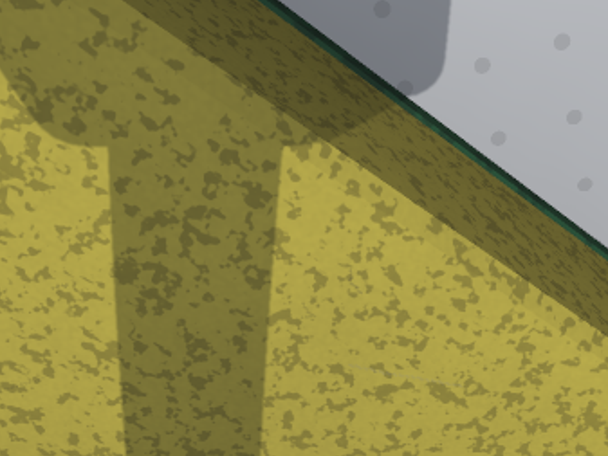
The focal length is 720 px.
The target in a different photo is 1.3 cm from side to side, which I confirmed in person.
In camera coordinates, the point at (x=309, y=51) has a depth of 9.3 cm.
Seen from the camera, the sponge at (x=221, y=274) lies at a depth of 7.9 cm.
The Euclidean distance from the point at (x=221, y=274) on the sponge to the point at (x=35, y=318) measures 2.2 cm.
